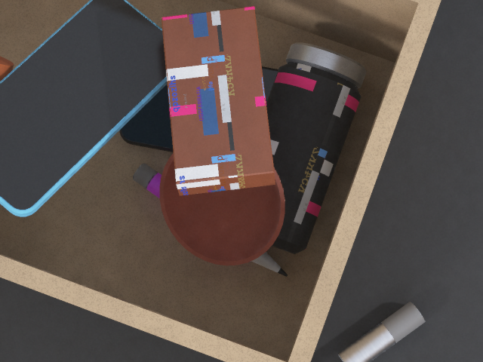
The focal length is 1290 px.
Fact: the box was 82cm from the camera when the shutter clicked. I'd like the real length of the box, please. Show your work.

Distance from the camera = 82.0 cm (from the question)
Edge pixels: (205, 12), (226, 189)
Size in pixels = √((226 - 205)² + (189 - 12)²) = 178 px
True size = distance from the camera × size in pixels / focal length = 82.0 × 178 / 1290 = 11.3 cm
